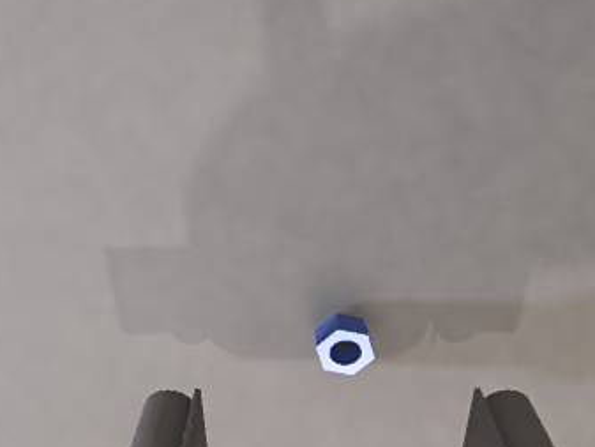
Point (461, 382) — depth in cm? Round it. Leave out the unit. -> 18
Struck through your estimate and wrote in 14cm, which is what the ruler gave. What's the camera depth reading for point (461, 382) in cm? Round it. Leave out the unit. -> 14
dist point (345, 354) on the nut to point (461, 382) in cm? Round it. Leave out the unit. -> 3
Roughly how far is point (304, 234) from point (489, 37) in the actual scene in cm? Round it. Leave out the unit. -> 5
